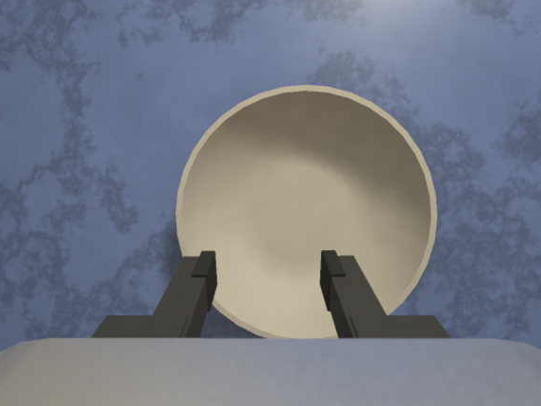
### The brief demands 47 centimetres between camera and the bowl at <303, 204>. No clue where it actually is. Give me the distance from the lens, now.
Approximately 19.6 centimetres.

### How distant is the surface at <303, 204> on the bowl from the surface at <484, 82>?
Approximately 12.7 centimetres.

